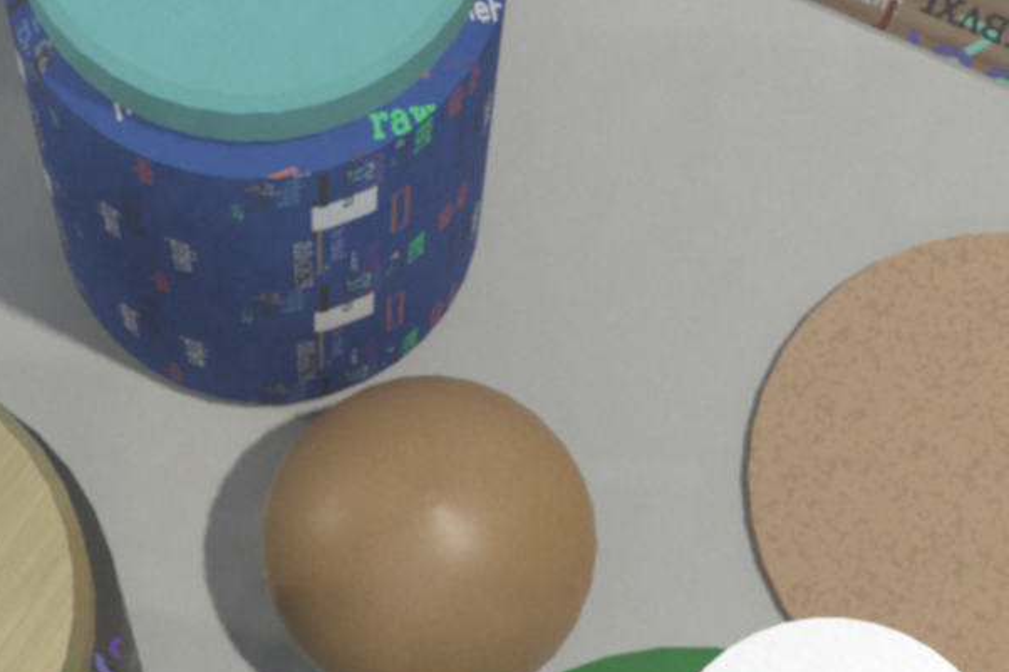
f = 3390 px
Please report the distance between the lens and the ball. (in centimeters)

54.4 centimeters

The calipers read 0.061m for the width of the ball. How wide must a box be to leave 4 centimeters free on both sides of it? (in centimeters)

14.1 centimeters

